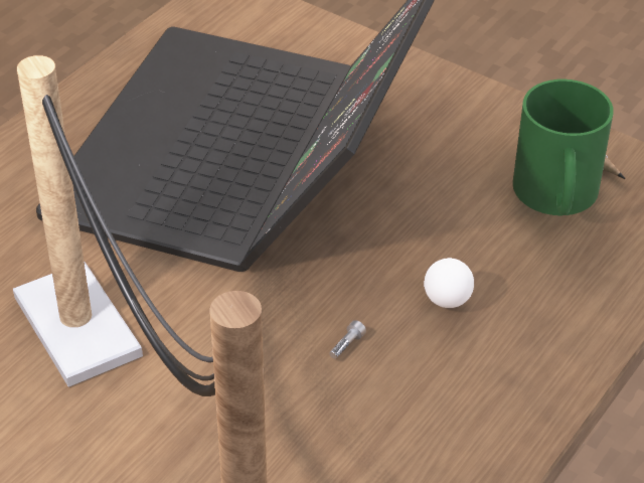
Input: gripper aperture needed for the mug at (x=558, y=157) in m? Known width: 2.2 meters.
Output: I think there's been a mix-up: it looks like 0.08 meters, not 2.2 meters.
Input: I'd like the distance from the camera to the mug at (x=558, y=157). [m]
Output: Approximately 1.32 meters.
